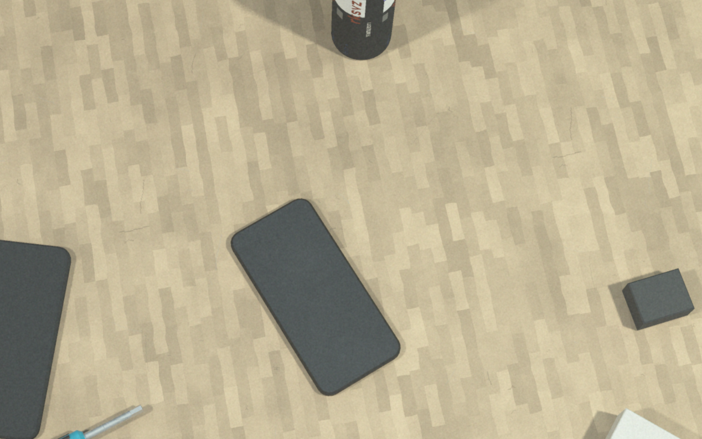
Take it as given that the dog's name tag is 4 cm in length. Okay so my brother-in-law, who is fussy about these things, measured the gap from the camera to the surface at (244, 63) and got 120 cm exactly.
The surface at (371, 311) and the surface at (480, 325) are 9.3 cm apart.
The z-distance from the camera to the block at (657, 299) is 111.5 cm.
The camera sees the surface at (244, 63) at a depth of 120 cm.
